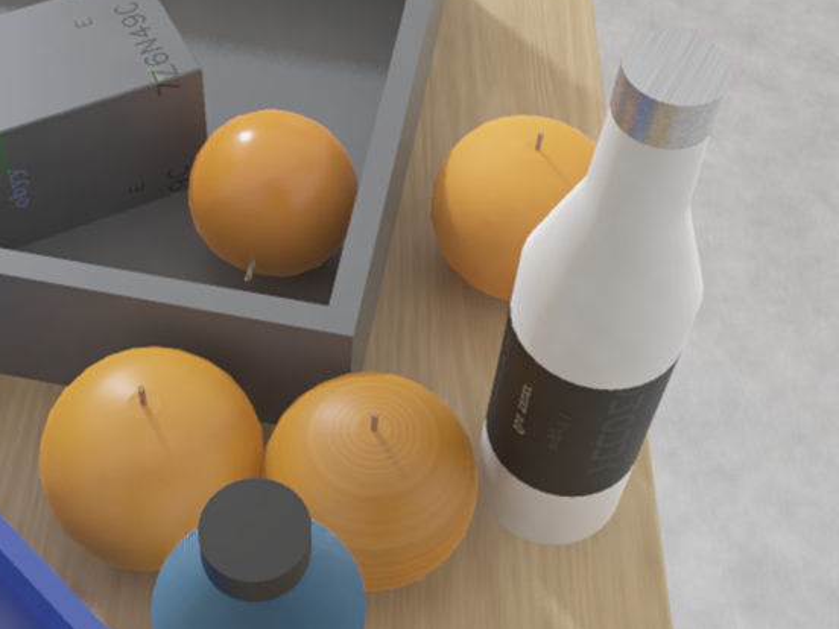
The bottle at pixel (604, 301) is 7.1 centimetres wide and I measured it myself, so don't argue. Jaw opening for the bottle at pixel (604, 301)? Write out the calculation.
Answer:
Real size ≈ 7.1 cm (given)
No estimate is needed, so the answer is 7.1 cm.
